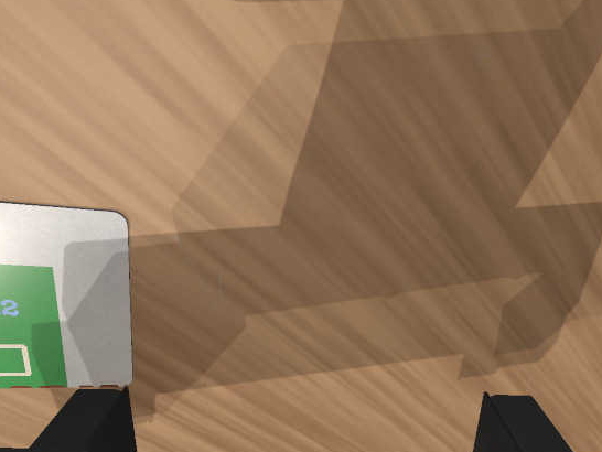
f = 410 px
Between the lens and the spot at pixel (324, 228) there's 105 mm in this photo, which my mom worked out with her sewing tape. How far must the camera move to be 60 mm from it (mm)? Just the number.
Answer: 45
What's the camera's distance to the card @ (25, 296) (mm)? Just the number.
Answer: 101
